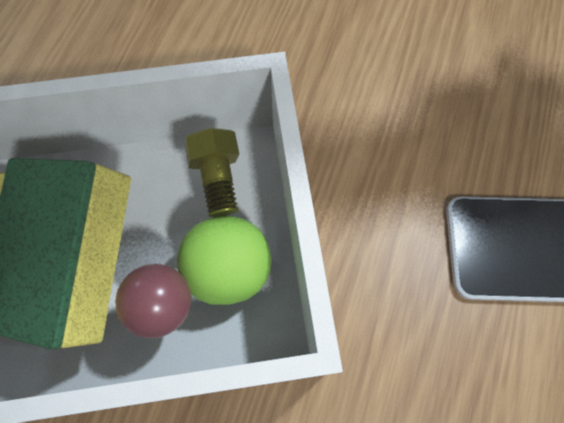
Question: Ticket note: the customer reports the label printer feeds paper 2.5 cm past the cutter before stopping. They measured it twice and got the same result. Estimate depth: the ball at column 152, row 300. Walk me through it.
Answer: Actual size ~ 4.1 cm
Opposite edges: (115, 300), (190, 300)
Size in pixels = 190 - 115 = 75 px
Focal length ~ 450 px
Depth = focal length * actual size / size in pixels = 450 * 4.1 / 75 = 24.6 cm
